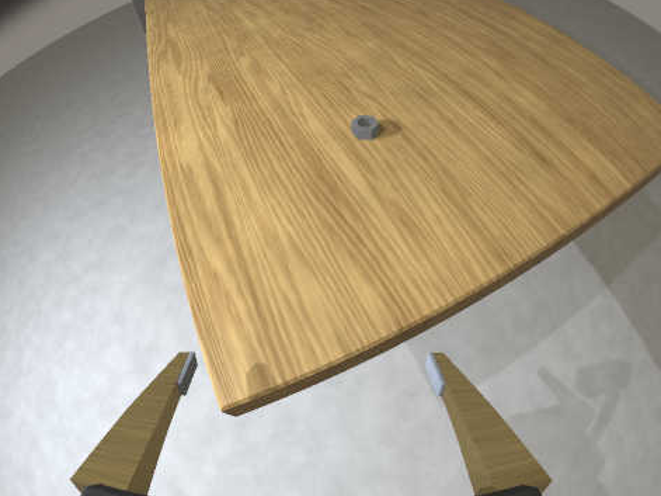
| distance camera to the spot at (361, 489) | 24.5 in |
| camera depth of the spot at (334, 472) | 25.5 in |
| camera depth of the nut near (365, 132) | 10.4 in |
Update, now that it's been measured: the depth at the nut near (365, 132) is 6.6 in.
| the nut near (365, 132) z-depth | 6.6 in |
